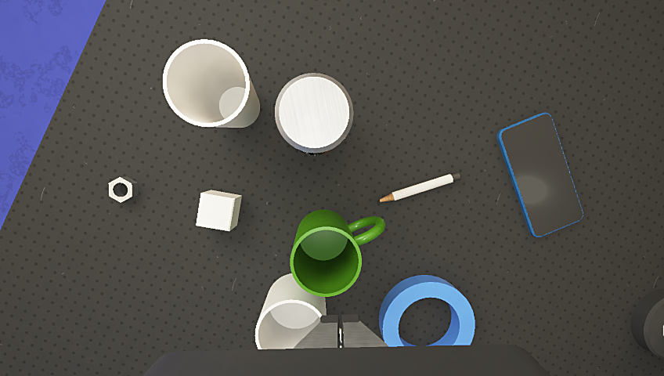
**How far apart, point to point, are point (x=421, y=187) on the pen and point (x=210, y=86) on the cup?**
Approx. 10.4 inches.

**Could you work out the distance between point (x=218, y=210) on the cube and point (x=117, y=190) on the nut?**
Approx. 5.2 inches.

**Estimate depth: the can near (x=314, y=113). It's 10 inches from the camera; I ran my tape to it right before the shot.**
10 inches.

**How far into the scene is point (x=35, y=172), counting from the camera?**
Approx. 14.2 inches.

